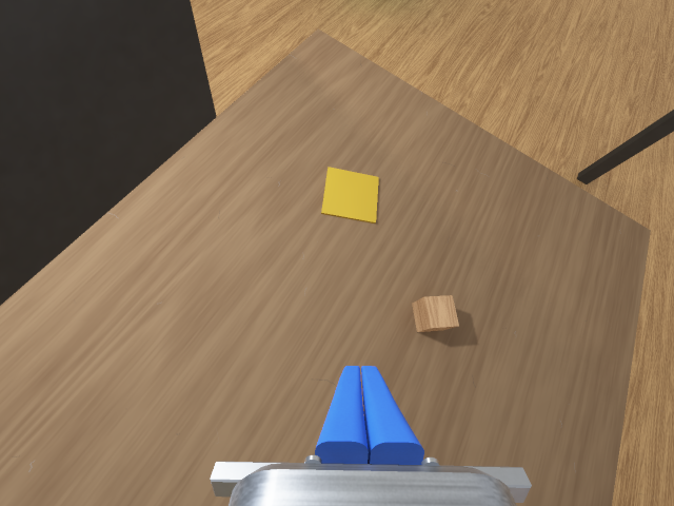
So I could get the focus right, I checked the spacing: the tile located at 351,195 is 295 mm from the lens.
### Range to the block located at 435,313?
243 mm

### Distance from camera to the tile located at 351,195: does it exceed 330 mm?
No

